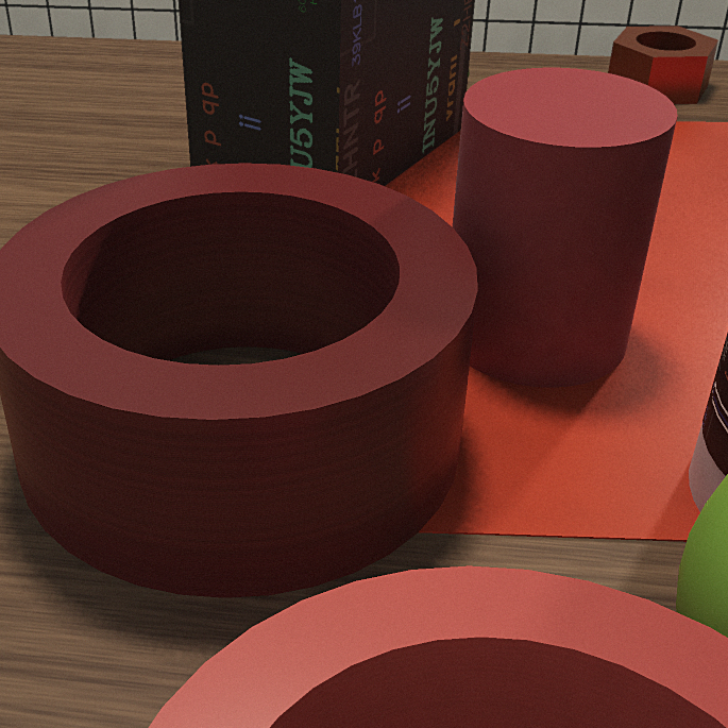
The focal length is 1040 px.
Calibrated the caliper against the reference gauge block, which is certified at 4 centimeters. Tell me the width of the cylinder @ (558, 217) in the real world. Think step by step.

Distance from the camera ≈ 26.6 cm
Edges: (452, 218), (650, 236)
Size in the image = √((650 - 452)² + (236 - 218)²) = 199 px
Actual size = distance from the camera × size in the image / focal length = 26.6 × 199 / 1040 = 5.1 cm
